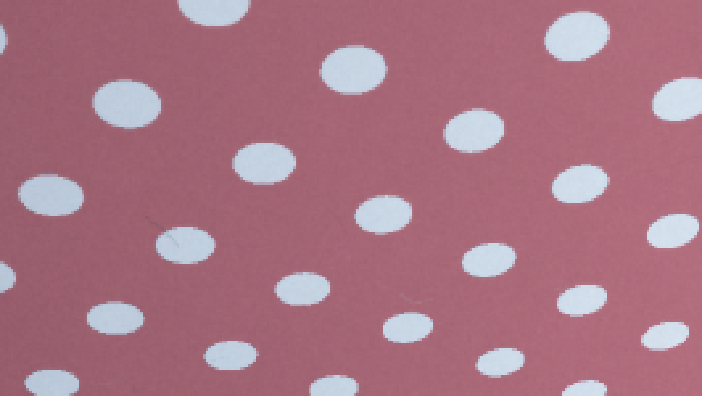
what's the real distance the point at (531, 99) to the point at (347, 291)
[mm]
91mm
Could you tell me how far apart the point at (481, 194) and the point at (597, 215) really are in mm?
37mm
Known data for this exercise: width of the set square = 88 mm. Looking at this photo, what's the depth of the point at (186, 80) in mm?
313mm
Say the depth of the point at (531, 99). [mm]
326mm
